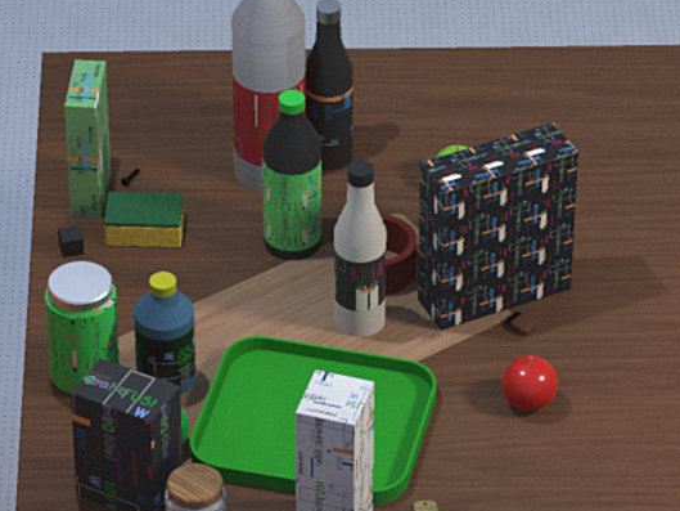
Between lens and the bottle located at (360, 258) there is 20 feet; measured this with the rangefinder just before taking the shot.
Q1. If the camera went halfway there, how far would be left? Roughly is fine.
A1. 10 feet

